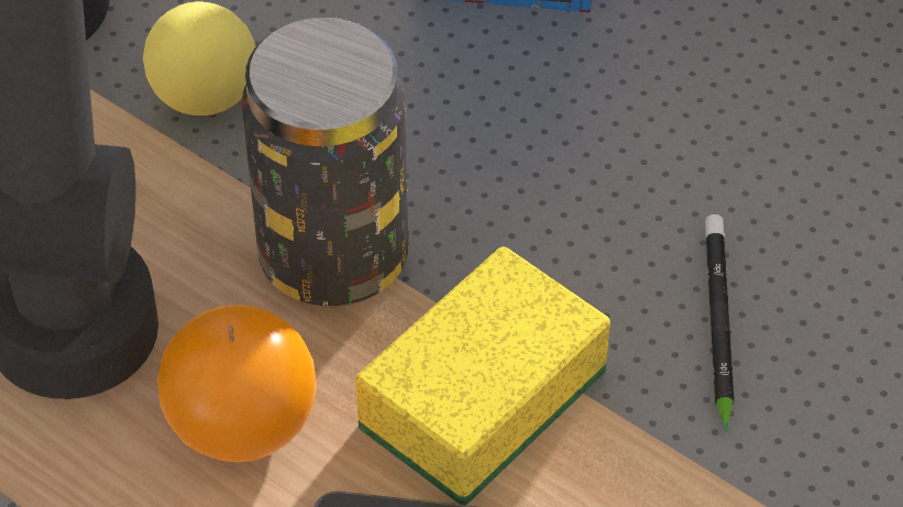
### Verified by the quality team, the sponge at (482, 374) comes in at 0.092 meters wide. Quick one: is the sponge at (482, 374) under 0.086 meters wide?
No.

